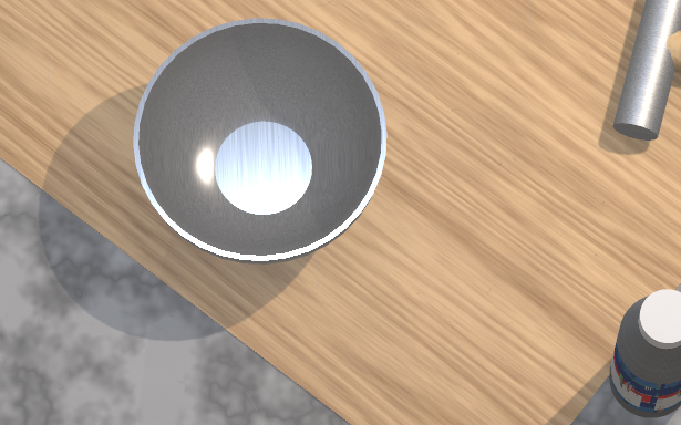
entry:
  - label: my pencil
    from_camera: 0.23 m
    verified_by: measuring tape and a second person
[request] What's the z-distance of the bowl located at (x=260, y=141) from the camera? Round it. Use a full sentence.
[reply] The z-distance from the camera to the bowl located at (x=260, y=141) is 2.2 m.
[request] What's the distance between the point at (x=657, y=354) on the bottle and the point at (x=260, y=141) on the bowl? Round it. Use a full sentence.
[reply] As the crow flies, the point at (x=657, y=354) on the bottle to the point at (x=260, y=141) on the bowl is 0.3 m.
